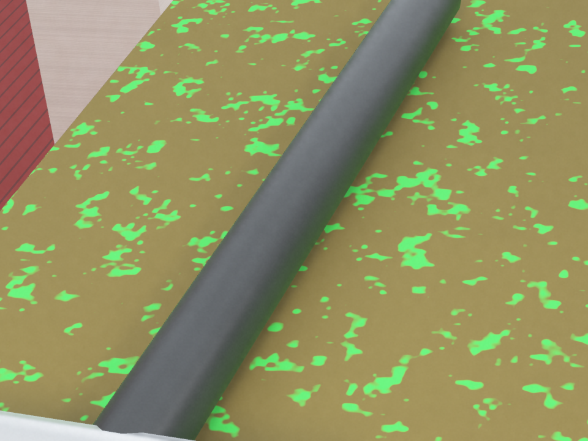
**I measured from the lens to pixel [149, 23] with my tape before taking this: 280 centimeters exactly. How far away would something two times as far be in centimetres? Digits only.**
560

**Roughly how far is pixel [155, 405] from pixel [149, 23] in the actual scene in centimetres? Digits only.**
227.9

